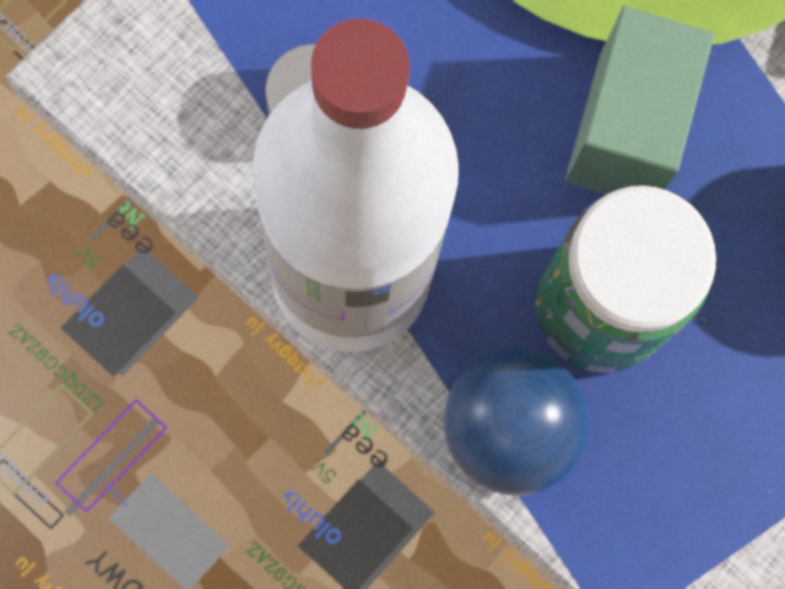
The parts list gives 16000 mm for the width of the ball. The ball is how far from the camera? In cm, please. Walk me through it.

16000 mm can't be right, so I'll go by the picture.
Real size ≈ 6.5 cm
Opposite edges: (443, 422), (588, 422)
Size in pixels = 588 - 443 = 145 px
Focal length ≈ 1650 px
Depth = focal length * real size / size in pixels = 1650 * 6.5 / 145 = 74.0 cm
